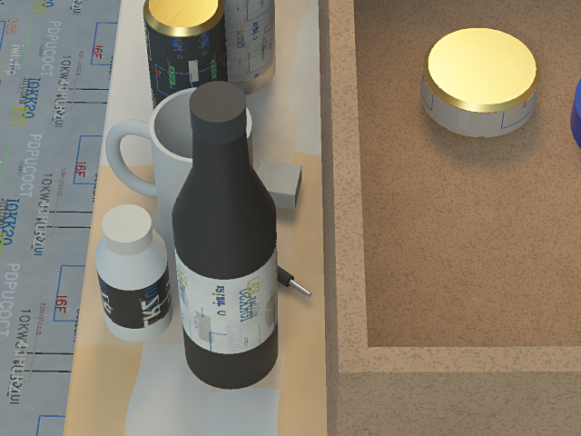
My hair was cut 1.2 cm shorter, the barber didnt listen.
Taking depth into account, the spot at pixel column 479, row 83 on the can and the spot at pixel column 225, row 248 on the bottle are 30.5 cm apart.
